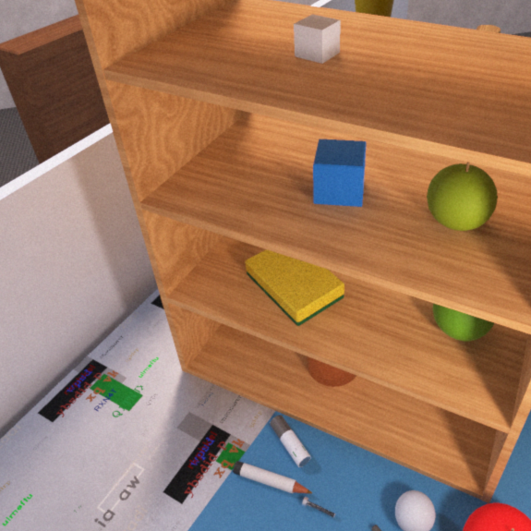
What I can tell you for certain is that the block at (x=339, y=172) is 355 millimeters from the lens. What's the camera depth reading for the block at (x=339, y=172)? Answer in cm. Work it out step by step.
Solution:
Distance from the camera ≈ 35.5 cm (as stated)
There's nothing to calculate: the depth is 35.5 cm.
